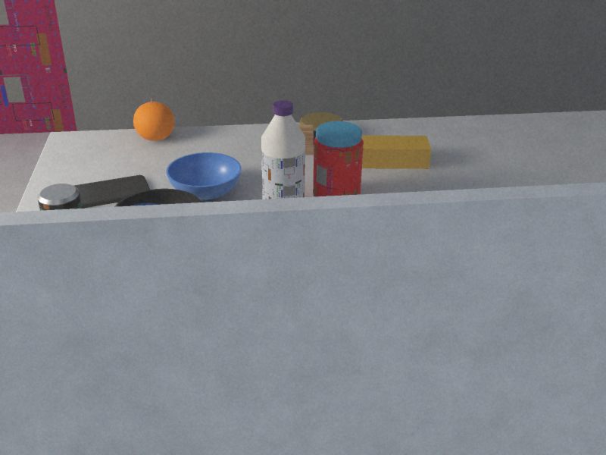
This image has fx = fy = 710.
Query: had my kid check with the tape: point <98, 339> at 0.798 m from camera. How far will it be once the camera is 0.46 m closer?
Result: 0.338 m
